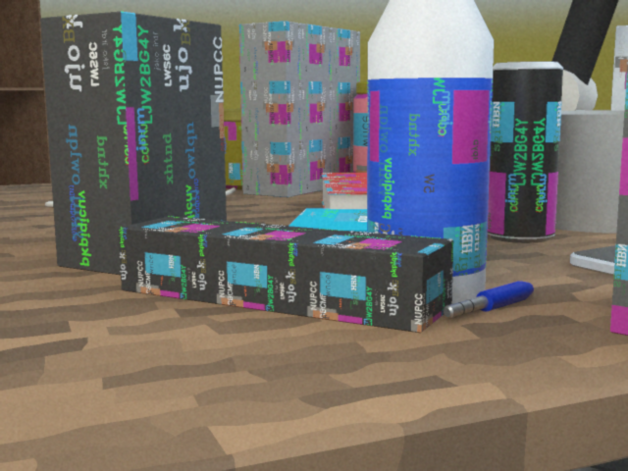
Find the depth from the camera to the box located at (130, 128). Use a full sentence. The range from the camera to the box located at (130, 128) is 0.461 meters.
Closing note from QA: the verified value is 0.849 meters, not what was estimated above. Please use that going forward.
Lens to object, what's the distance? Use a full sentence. The distance from the camera to the box located at (130, 128) is 0.849 meters.
